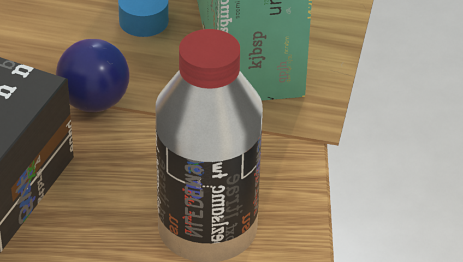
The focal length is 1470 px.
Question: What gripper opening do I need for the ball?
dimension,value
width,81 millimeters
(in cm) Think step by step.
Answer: Actual size ≈ 8.1 cm (from the question)
Answer: 8.1 cm
